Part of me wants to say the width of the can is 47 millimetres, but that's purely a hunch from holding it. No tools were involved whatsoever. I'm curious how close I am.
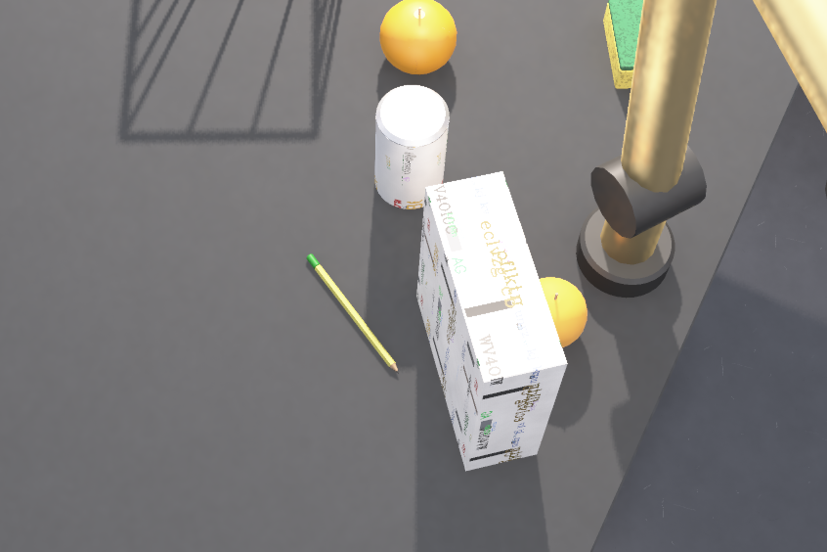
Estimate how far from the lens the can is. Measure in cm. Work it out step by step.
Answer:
Actual size ~ 6.3 cm
Endpoints: (376, 146), (446, 147)
Apparent size = sqrt((446 - 376)**2 + (147 - 146)**2) = 70 px
Focal length ~ 1320 px
Depth = focal length * actual size / apparent size = 1320 * 6.3 / 70 = 118.8 cm
